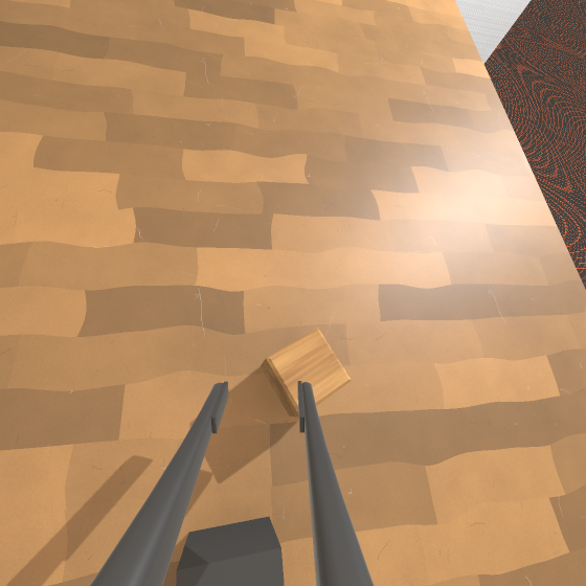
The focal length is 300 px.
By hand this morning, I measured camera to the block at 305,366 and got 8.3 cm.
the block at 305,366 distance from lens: 8.3 cm
